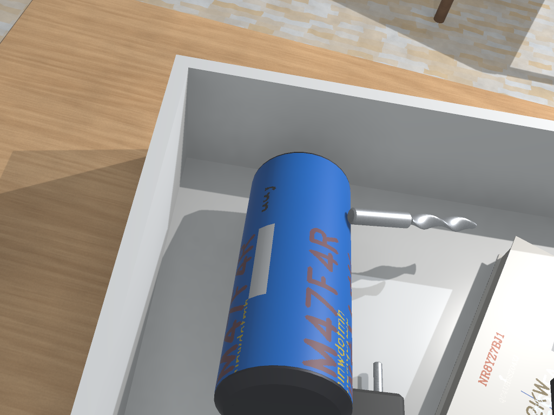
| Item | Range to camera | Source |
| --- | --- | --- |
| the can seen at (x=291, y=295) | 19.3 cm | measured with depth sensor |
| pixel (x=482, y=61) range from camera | 120.1 cm |
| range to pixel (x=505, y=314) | 24.9 cm |
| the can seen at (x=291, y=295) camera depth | 19.3 cm |
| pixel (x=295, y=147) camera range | 27.9 cm |
